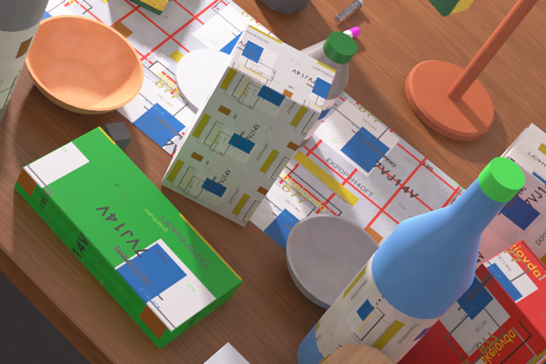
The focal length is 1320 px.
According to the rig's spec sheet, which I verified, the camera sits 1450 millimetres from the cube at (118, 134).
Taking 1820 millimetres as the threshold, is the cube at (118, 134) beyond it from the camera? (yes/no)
no
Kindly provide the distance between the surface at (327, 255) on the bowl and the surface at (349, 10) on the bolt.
412 millimetres
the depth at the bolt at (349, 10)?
1758 millimetres
